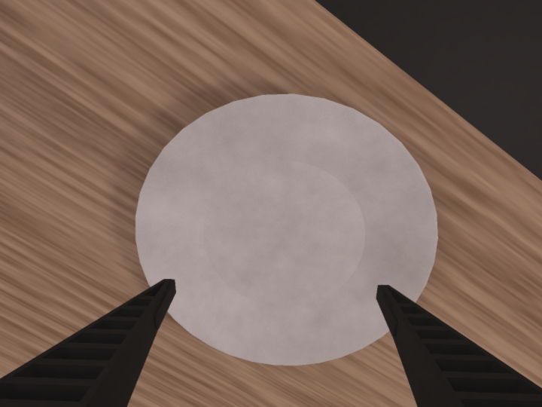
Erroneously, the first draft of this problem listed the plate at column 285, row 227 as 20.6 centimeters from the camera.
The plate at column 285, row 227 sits 29.4 centimeters from the camera.
